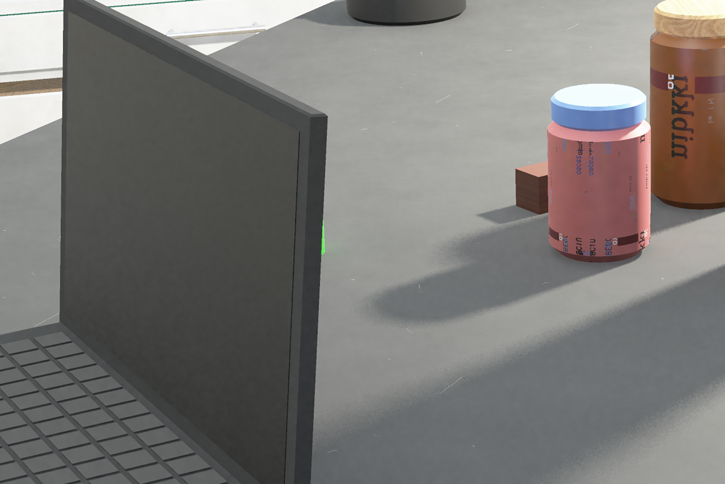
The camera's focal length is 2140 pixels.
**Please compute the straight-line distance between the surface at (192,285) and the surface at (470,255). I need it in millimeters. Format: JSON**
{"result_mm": 326}

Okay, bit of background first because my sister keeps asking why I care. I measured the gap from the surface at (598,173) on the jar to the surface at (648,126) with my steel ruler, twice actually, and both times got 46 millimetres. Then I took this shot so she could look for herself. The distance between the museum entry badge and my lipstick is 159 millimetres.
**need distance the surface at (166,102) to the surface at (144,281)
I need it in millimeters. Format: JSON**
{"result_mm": 98}

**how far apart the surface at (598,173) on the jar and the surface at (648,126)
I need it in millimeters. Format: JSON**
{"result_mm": 46}

